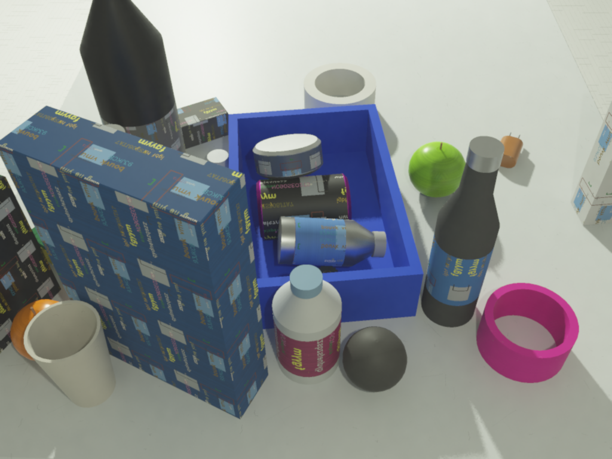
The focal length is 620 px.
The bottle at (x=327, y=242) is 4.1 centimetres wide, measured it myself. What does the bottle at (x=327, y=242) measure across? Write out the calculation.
Real size ≈ 4.1 cm, as given
Answer: 4.1 cm
